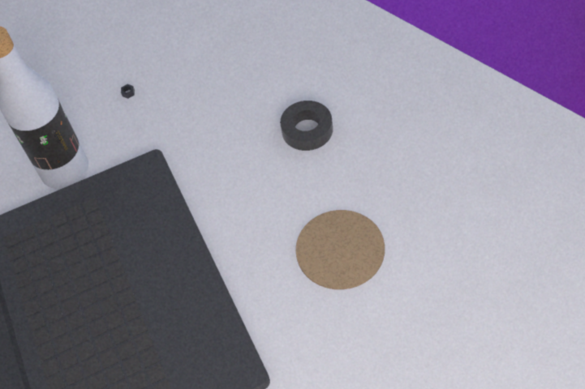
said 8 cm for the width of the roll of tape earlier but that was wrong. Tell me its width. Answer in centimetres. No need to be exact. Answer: approx. 6 cm
